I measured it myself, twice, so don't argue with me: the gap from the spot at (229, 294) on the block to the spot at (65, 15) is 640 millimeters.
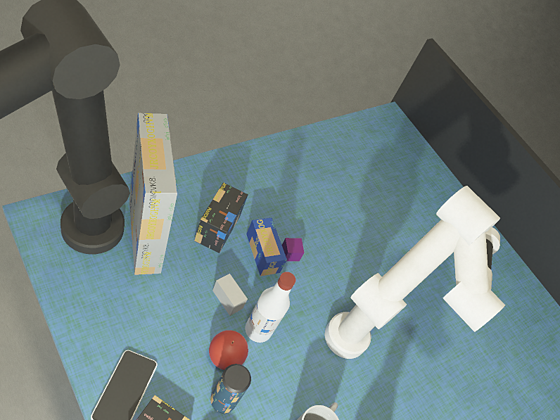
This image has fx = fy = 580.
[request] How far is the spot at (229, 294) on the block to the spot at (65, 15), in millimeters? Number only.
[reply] 640
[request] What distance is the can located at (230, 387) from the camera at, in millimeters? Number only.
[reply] 1024
